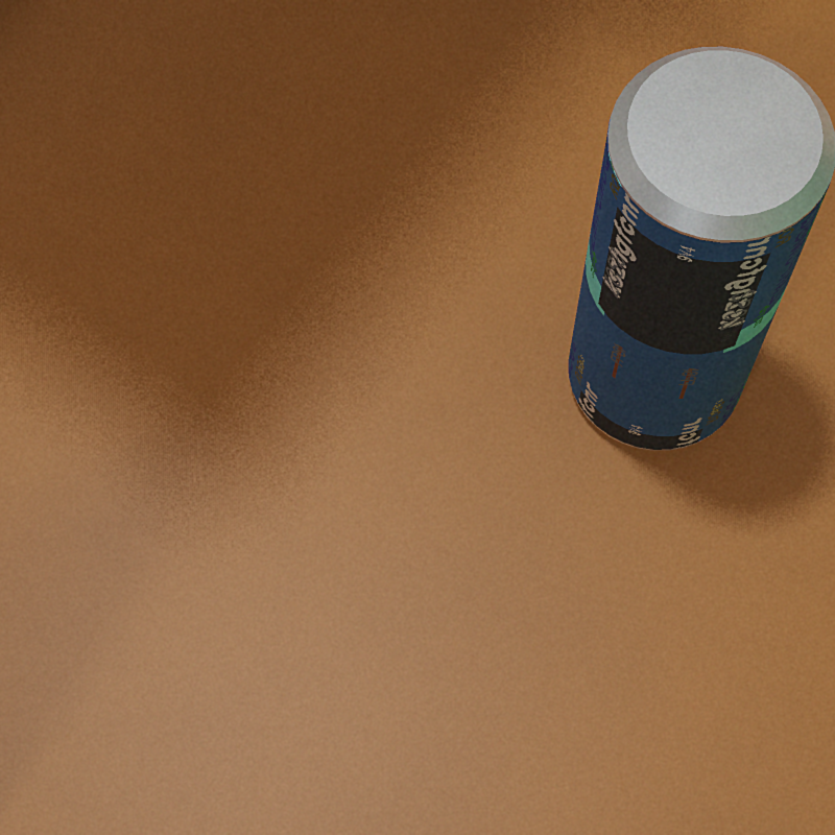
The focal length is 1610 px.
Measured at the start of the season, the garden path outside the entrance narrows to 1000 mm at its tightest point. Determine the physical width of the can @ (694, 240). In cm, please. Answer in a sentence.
It's about 5.2 cm across.
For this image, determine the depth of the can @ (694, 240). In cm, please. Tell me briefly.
About 36.7 cm from the camera.
